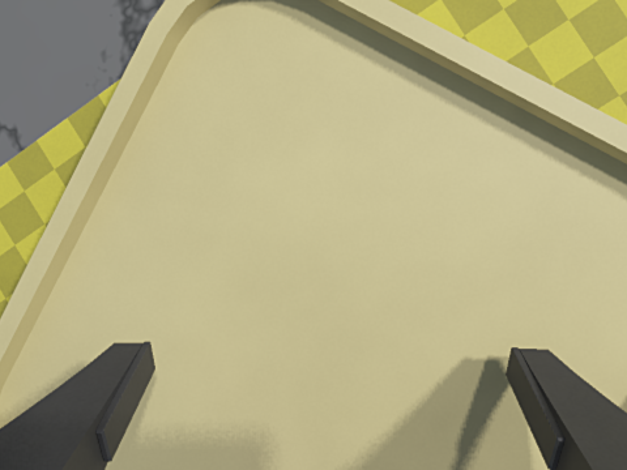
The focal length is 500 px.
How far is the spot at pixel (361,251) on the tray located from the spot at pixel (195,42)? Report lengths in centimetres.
Somewhere around 7.5 cm.
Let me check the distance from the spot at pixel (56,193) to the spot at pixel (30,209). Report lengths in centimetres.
The distance is about 1 cm.
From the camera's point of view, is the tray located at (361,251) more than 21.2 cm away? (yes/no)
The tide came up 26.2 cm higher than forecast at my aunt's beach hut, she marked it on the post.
no
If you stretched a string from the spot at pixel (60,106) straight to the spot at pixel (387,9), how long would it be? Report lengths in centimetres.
It's about 10.1 cm.
